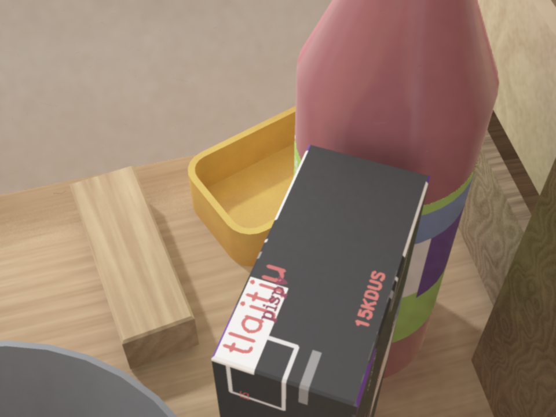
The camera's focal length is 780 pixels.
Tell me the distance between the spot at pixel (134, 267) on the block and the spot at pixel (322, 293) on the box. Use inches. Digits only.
8.5
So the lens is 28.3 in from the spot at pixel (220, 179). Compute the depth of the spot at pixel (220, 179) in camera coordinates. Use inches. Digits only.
28.3
